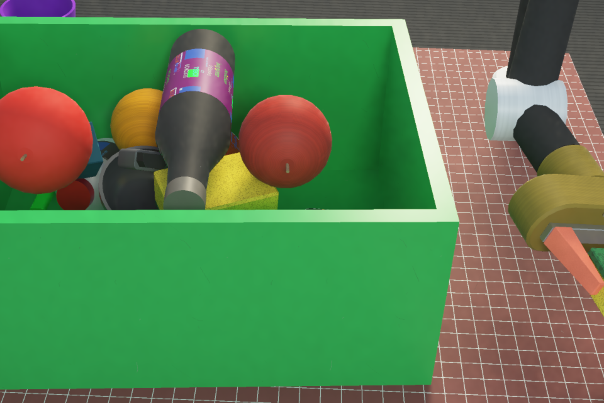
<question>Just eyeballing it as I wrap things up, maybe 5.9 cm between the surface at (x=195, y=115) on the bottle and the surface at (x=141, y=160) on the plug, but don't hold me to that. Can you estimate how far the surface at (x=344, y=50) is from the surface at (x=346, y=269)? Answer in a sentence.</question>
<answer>The distance is about 28.8 cm.</answer>
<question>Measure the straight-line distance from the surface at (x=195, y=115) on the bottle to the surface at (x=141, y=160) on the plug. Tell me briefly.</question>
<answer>Roughly 6.5 cm in a straight line.</answer>
